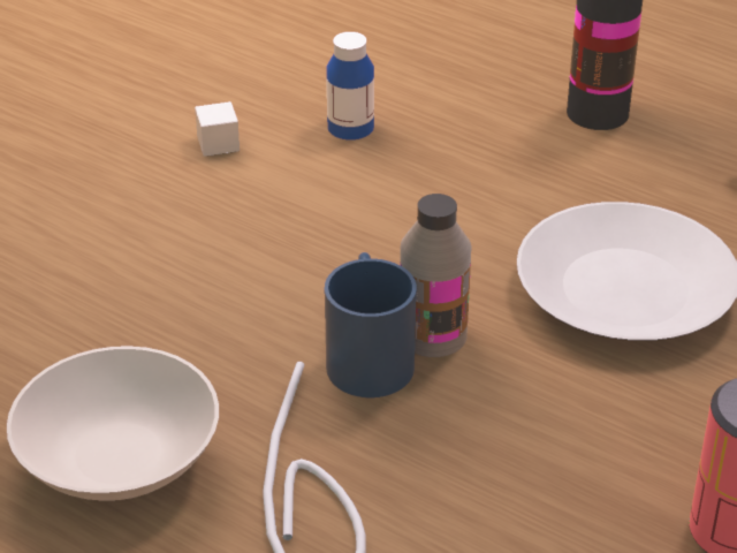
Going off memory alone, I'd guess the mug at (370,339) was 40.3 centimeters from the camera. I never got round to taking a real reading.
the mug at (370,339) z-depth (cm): 119.7
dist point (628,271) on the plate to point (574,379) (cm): 14.3
